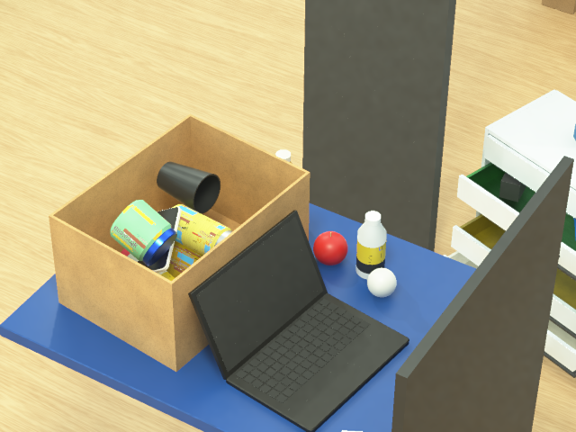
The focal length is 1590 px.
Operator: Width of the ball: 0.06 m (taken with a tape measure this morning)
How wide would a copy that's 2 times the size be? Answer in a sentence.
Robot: Going by the figure you gave, it's 0.12 m.
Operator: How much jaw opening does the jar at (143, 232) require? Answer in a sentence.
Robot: In reality, the jar at (143, 232) is 0.12 m wide.
